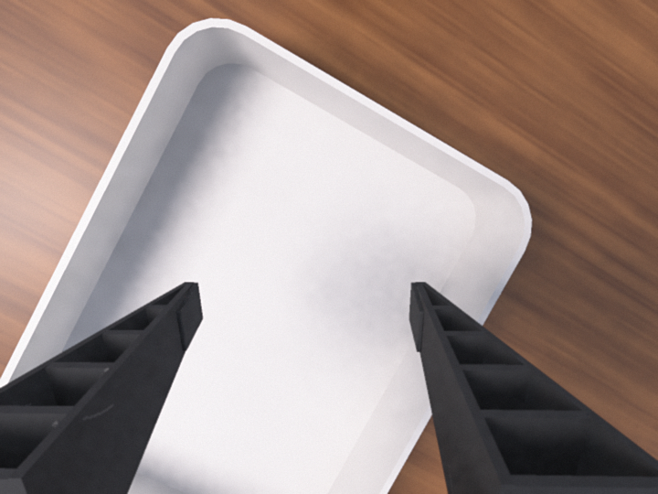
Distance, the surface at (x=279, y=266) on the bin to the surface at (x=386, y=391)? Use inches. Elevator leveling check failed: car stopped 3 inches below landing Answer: 3.6
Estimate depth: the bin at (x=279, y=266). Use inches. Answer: 9.6
